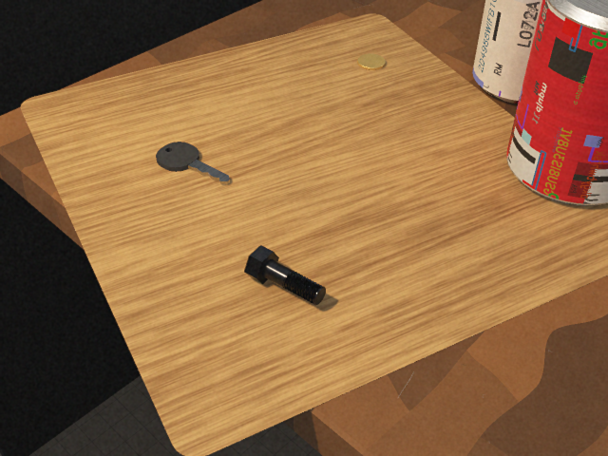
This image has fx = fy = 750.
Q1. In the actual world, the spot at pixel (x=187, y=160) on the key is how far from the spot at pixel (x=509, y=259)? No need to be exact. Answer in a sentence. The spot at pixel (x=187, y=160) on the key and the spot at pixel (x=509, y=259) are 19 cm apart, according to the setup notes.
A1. From the spot at pixel (x=187, y=160) on the key to the spot at pixel (x=509, y=259) it is 19 cm.

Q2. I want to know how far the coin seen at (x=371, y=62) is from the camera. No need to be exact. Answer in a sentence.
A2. In camera coordinates, the coin seen at (x=371, y=62) has a depth of 53 cm.

